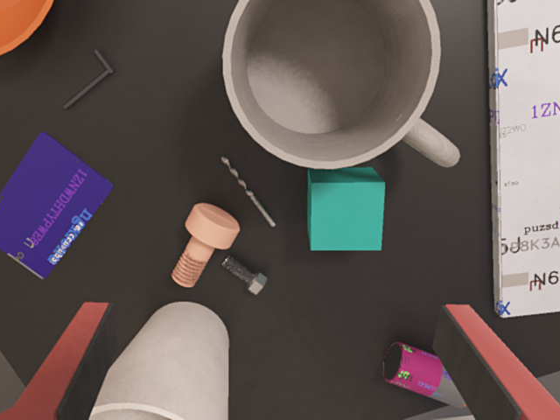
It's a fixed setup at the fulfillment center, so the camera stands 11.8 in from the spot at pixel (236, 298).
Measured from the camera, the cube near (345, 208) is 9.5 in away.
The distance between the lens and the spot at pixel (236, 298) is 11.8 in.
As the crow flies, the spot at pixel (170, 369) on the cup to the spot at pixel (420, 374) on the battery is 6.2 in.
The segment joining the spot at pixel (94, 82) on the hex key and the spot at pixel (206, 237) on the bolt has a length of 4.4 in.
